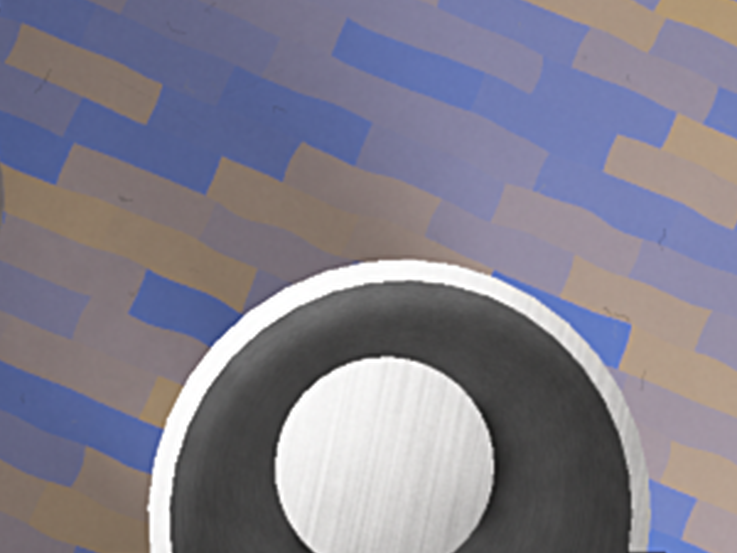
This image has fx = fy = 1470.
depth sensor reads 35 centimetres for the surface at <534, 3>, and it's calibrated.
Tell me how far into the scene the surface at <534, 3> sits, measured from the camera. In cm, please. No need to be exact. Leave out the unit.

35

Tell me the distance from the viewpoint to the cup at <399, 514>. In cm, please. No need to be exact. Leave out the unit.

34

